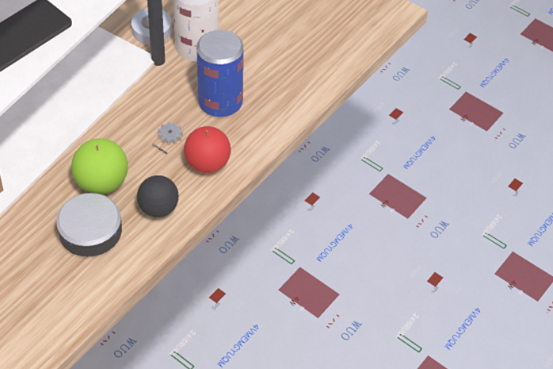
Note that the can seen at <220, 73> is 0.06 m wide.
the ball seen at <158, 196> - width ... 0.05 m.
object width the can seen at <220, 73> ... 0.06 m.
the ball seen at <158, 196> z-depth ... 1.5 m.
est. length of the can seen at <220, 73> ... 0.12 m.
